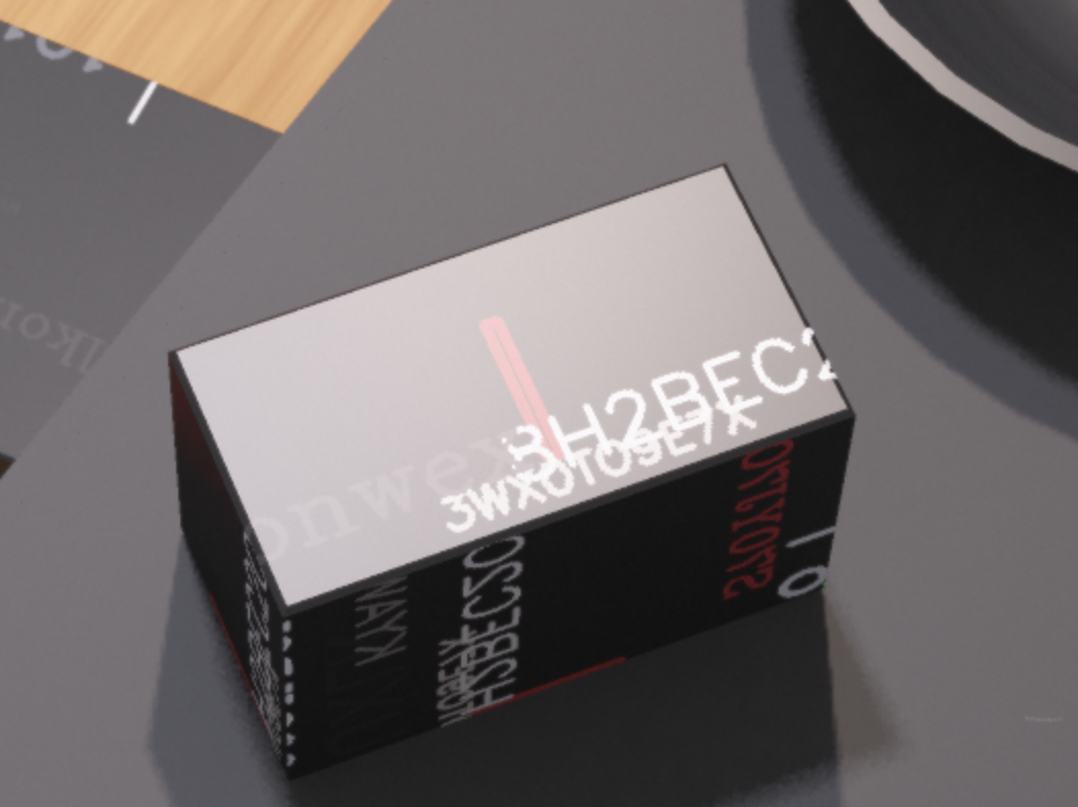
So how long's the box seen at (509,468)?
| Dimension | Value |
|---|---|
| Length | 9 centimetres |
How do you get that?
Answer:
Real size ≈ 9.0 cm (as stated)
There's nothing to calculate: the length is 9.0 cm.
